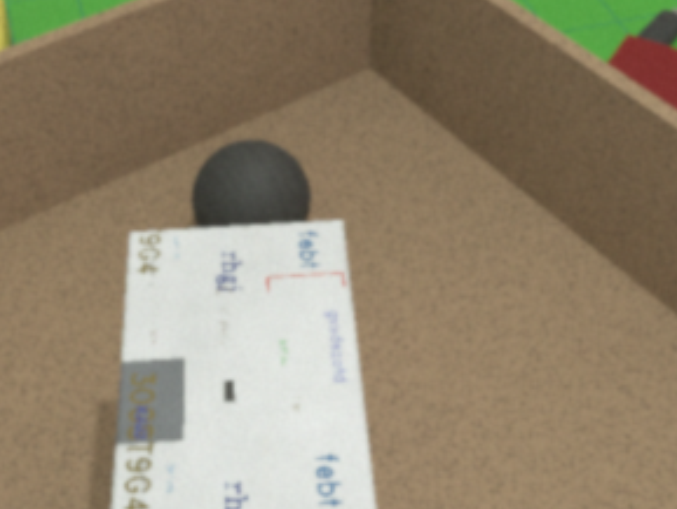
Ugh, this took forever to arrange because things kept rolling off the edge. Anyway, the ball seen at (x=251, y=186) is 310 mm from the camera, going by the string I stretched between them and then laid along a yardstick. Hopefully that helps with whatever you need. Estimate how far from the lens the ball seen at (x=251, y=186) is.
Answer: It's 310 mm.
